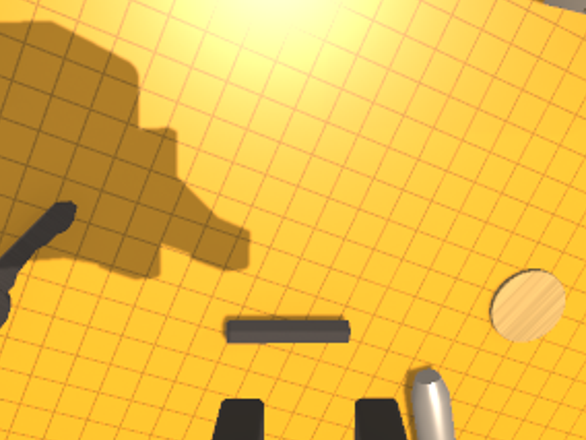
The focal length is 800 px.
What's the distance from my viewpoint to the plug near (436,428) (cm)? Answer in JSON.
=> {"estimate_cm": 25.1}
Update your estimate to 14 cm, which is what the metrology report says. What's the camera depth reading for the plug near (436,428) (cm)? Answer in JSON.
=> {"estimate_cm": 14}
